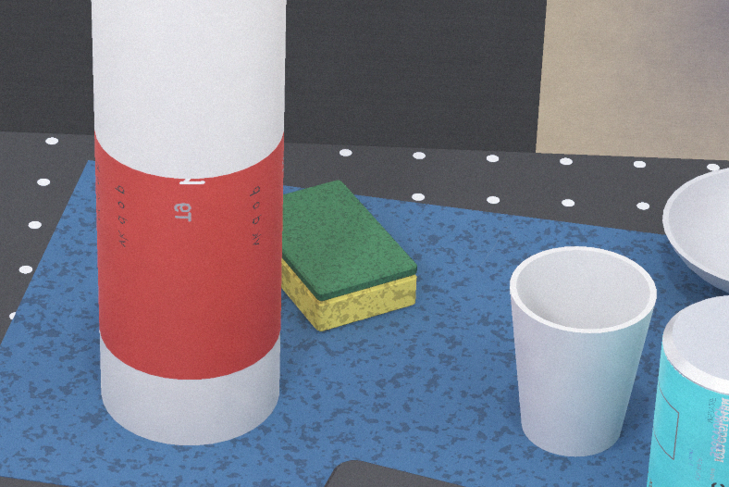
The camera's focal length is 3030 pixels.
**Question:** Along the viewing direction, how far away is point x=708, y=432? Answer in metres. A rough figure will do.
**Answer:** 1.4

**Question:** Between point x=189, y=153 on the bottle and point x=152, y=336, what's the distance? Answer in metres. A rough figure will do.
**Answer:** 0.1

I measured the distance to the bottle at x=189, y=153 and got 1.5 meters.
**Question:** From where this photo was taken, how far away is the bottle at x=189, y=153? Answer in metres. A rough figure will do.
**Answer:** 1.5

